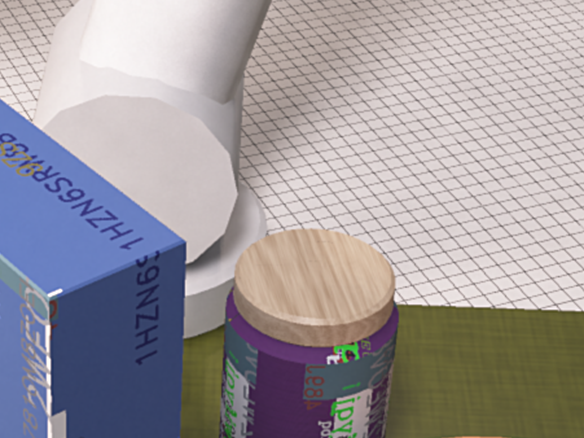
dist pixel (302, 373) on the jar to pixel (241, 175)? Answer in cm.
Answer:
32
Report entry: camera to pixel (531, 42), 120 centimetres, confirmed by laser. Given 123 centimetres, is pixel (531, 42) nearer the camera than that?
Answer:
yes
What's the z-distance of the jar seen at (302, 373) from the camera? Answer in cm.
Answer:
76
